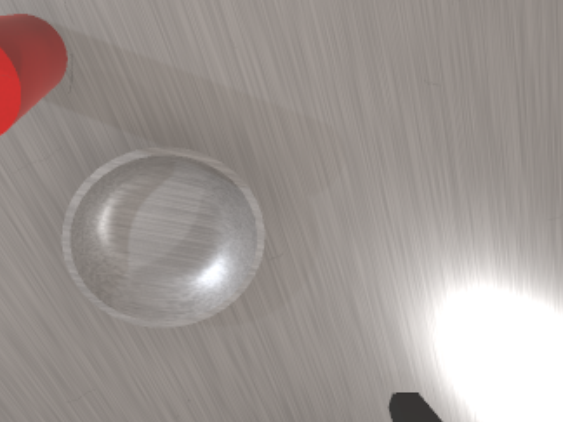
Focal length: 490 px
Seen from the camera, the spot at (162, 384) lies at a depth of 23.7 cm.
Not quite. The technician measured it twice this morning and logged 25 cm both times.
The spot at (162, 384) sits 25 cm from the camera.
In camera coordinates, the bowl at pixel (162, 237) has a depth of 21.4 cm.
